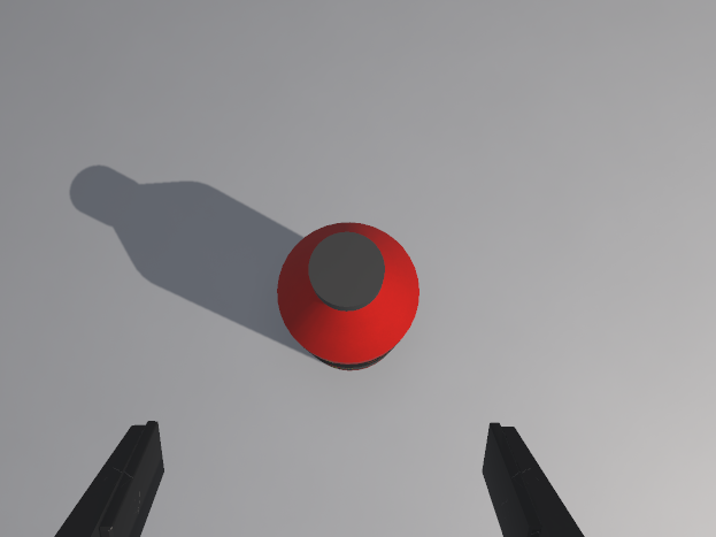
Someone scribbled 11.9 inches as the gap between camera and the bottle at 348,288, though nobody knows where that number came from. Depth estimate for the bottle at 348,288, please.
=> Looks like 8.8 inches.
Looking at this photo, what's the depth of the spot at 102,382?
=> 14.9 inches or so.
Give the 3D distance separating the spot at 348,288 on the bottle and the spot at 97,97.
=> That's roughly 12 inches.
